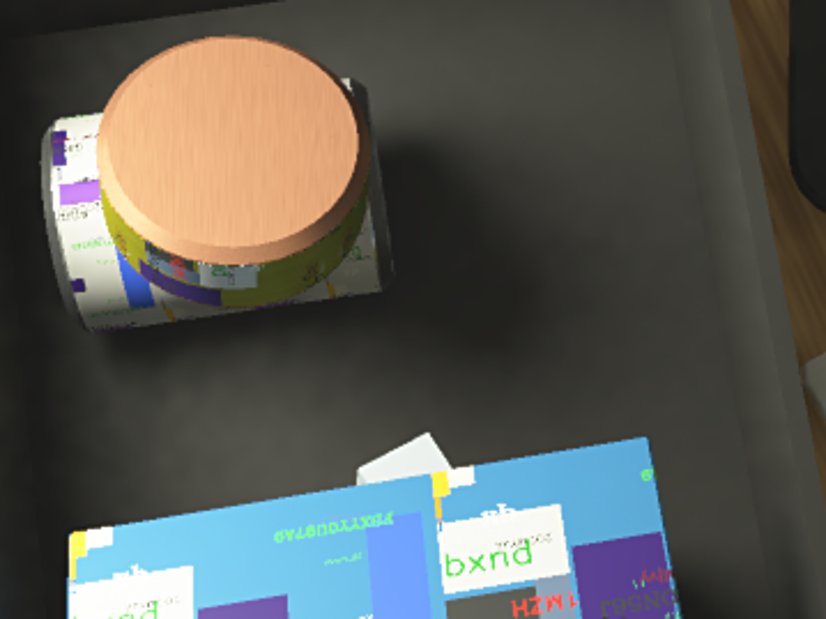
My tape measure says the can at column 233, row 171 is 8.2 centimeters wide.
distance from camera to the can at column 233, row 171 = 70.7 centimeters
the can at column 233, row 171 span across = 8.2 centimeters
